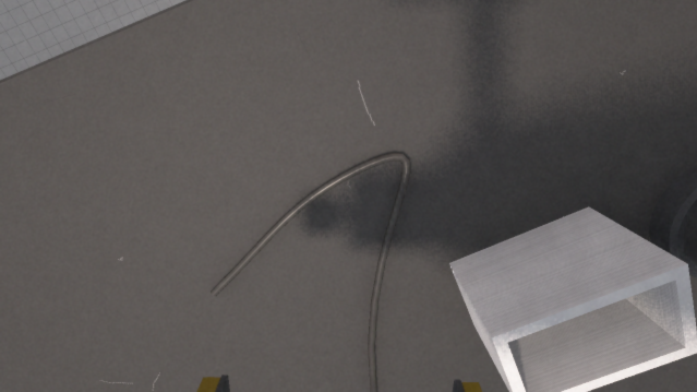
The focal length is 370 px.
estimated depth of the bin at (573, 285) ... 21 cm
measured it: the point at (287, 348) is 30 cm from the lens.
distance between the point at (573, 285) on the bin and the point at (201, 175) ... 24 cm
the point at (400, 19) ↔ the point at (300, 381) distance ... 29 cm
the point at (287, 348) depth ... 30 cm
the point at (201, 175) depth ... 25 cm
